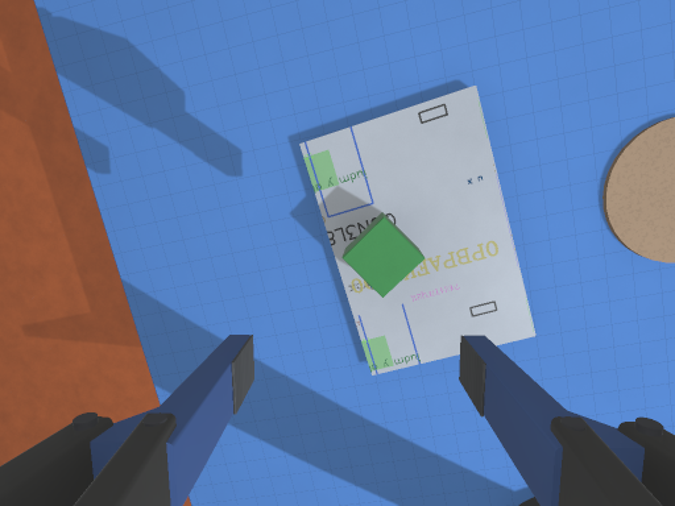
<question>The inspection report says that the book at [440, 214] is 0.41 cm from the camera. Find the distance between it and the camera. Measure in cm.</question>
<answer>It looks closer to 26.5 cm, so I'd double-check that 0.41 cm.</answer>
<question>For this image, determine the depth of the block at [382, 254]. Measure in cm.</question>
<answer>23.8 cm</answer>
